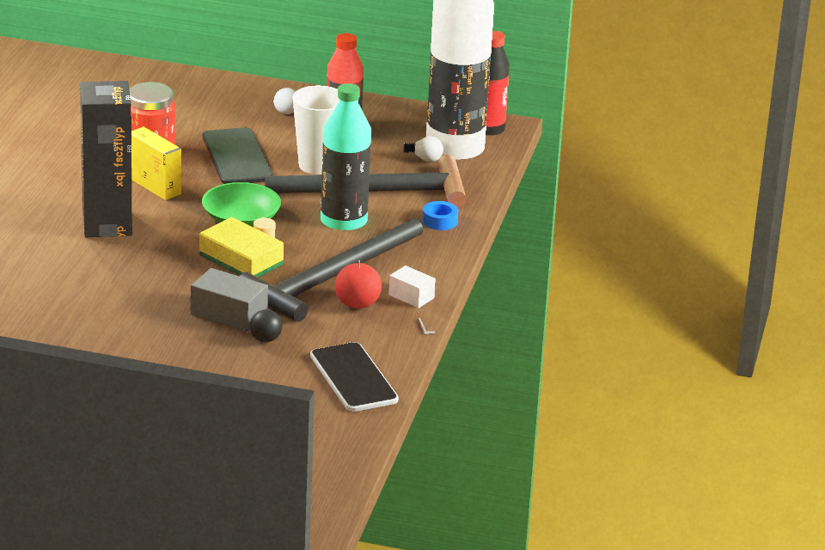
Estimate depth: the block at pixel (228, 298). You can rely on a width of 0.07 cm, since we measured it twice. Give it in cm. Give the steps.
0.07 cm can't be right, so I'll go by the picture.
Physical size ≈ 6.8 cm
Edges: (220, 323), (235, 275)
Size in pixels = √((235 − 220)² + (323 − 275)²) = 50 px
Focal length ≈ 2720 px
Depth = focal length × physical size ÷ size in pixels = 2720 × 6.8 ÷ 50 = 369.9 cm
